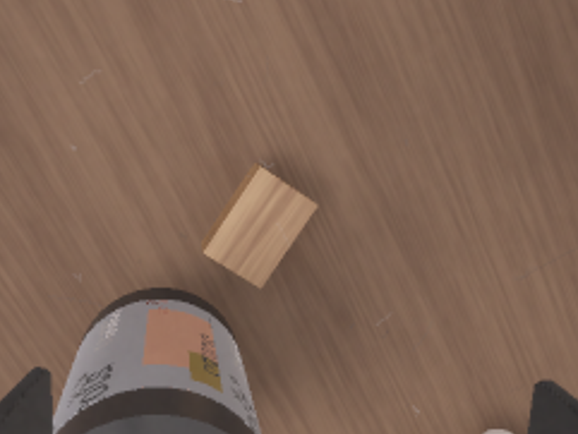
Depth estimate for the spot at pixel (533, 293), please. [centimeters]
I'd estimate 28 cm.
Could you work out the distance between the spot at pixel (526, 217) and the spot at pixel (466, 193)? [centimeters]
About 2.9 cm.
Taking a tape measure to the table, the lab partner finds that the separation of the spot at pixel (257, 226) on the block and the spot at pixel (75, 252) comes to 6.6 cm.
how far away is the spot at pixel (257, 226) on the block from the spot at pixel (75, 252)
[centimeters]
The stated value is 6.6 cm.
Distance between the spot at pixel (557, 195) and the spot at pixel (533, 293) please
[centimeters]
It comes to 4 cm.
